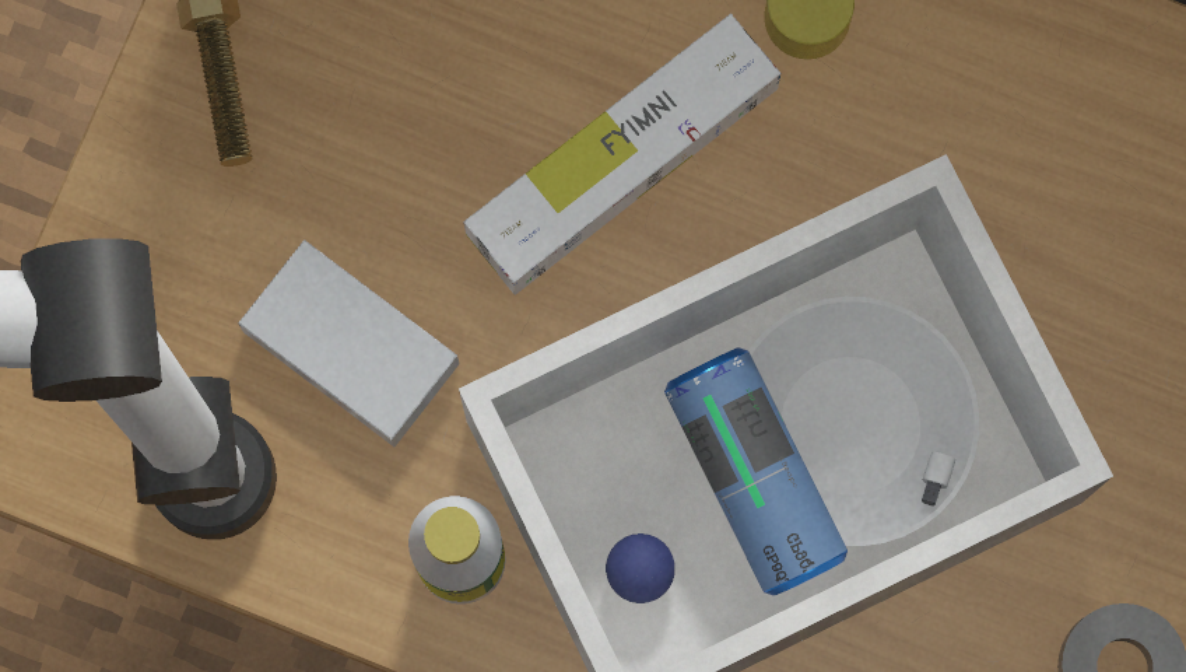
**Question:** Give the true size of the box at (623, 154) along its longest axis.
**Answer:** Approximately 20 centimeters.

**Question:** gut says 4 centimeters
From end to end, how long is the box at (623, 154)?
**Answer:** Approximately 20 centimeters.

